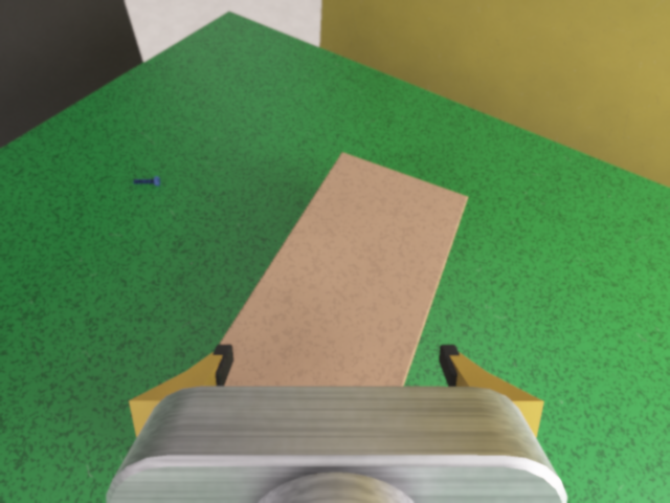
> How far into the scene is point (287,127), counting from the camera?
~0.386 m.
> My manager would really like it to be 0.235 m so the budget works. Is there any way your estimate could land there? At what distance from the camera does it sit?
~0.386 m.
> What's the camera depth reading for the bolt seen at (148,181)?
~0.331 m.
